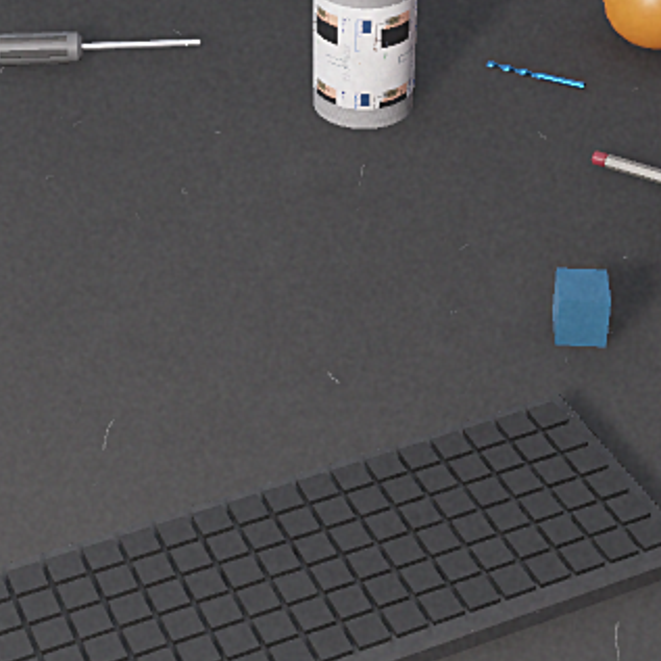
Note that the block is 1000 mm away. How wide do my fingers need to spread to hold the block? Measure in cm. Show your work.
Distance from the camera: about 100.0 cm (as stated)
Edges: (553, 307), (609, 307)
Size in pixels = 609 - 553 = 56 px
Focal length: about 1840 px
Physical size = distance from the camera * size in pixels / focal length = 100.0 * 56 / 1840 = 3.0 cm
